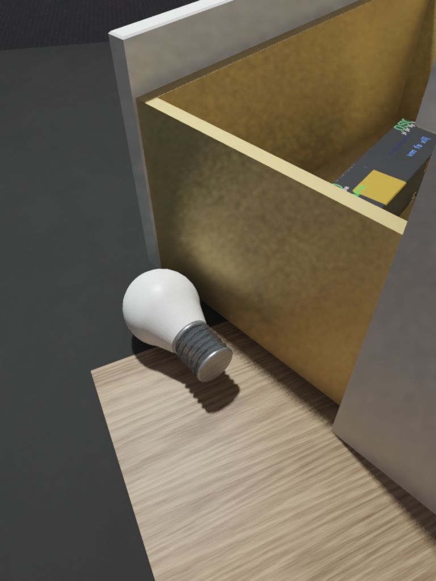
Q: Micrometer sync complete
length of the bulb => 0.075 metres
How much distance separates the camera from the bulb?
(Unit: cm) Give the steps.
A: True size = 7.5 cm (your figure)
Edges: (129, 285), (231, 355)
Size in the image = √((231 - 129)² + (355 - 285)²) = 124 px
Focal length ≈ 470 px
Distance = focal length · true size / size in the image = 470 · 7.5 / 124 = 28.4 cm
